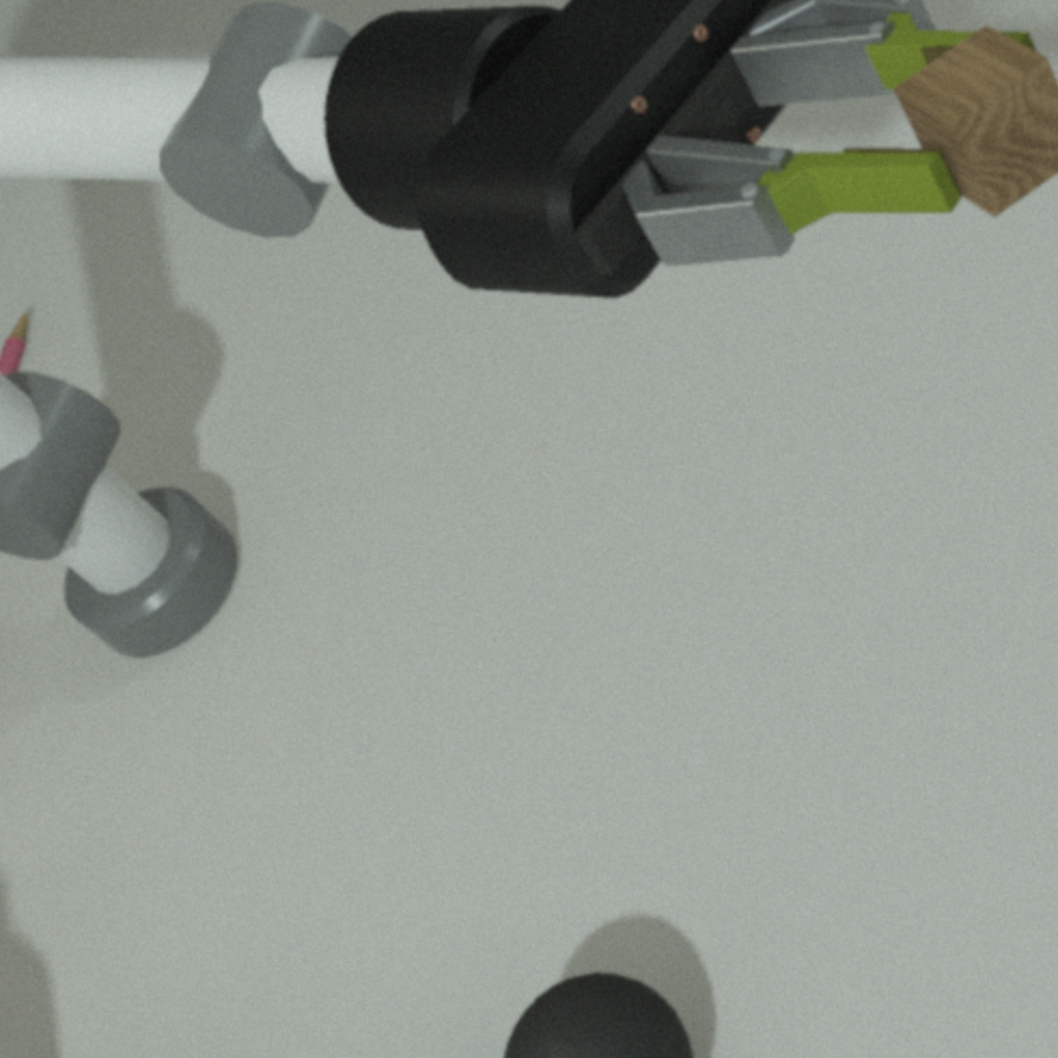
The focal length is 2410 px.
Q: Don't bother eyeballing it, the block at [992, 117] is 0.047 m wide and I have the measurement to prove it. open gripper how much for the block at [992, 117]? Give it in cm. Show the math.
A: Real span ≈ 4.7 cm (given)
There's nothing to calculate: the width is 4.7 cm.
